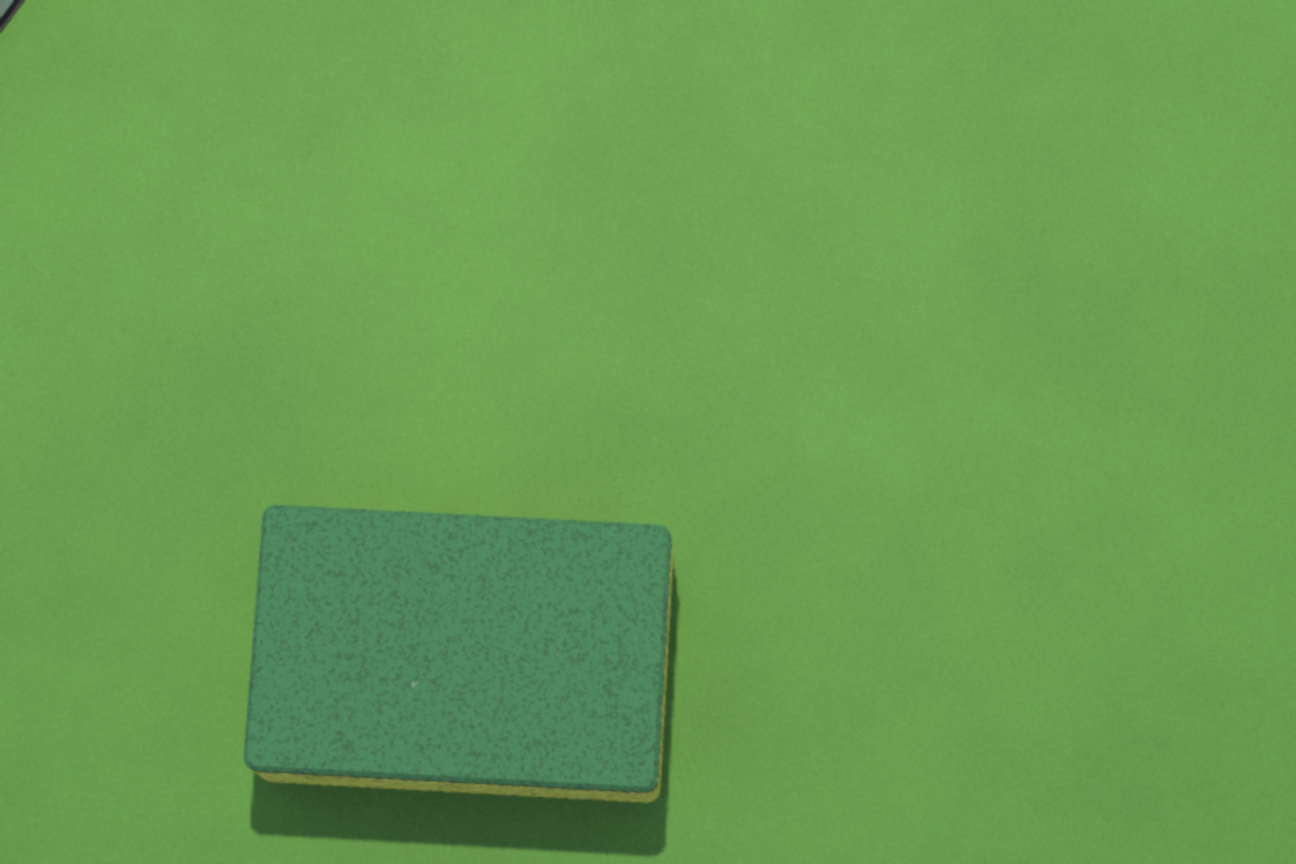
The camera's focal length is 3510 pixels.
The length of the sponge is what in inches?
Approximately 3.6 inches.
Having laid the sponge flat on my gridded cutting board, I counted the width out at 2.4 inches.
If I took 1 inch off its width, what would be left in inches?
That would be 1.4 inches.
